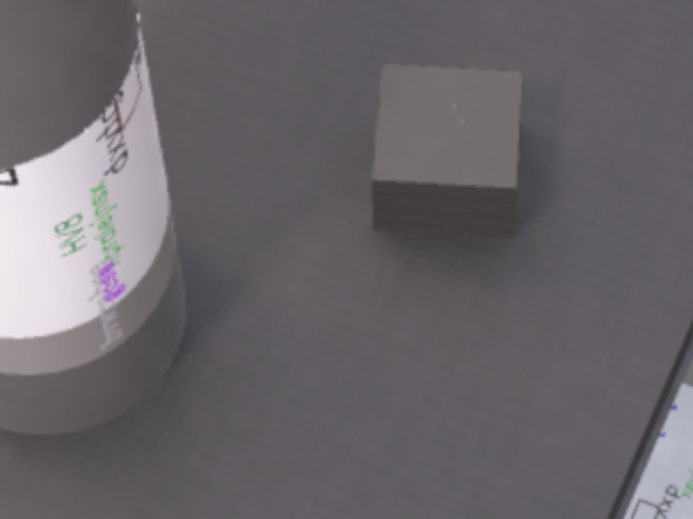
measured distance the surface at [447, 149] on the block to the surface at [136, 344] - 11 centimetres
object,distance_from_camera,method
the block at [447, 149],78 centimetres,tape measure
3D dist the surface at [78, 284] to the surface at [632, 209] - 19 centimetres
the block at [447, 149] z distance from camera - 78 centimetres
